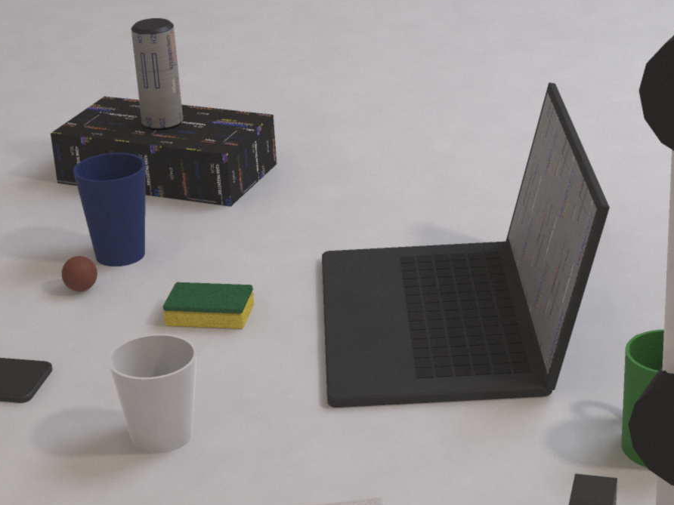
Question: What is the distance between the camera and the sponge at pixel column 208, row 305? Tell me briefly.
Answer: About 1.62 m.

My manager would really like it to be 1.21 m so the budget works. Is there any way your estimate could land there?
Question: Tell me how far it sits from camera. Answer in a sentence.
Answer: The depth is 1.62 m.

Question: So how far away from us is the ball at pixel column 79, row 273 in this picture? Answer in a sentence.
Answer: I'd say 1.7 m.

